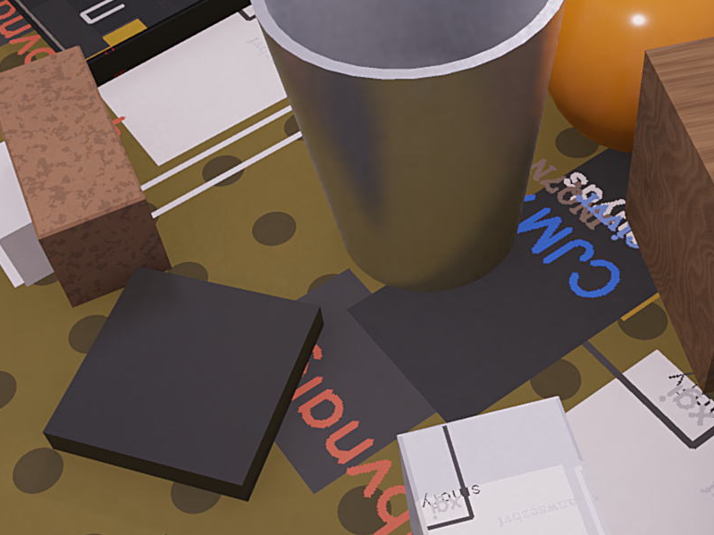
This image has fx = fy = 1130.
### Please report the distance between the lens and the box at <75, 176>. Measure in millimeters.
About 314 millimetres.

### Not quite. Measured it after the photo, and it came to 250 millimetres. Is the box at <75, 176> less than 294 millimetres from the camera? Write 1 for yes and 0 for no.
1

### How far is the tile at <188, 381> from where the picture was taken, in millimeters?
The camera is 236 millimetres from the tile at <188, 381>.

